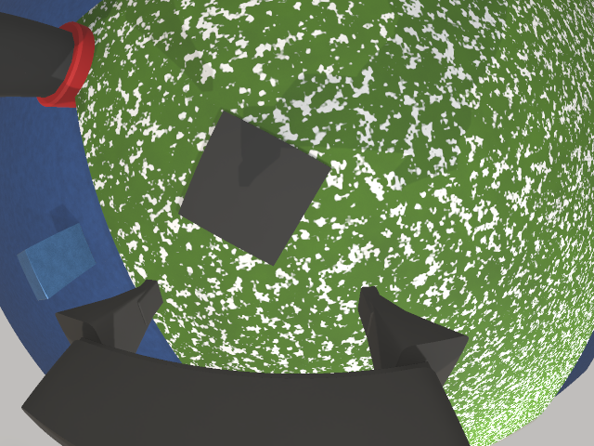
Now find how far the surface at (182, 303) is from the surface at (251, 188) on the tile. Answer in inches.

5.2 inches

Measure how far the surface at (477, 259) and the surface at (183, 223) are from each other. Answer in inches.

10.4 inches

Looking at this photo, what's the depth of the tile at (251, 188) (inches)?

7 inches

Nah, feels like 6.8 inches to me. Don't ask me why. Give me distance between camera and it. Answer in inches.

7 inches

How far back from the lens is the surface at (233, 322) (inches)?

8.7 inches

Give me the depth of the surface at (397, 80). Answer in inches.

6 inches

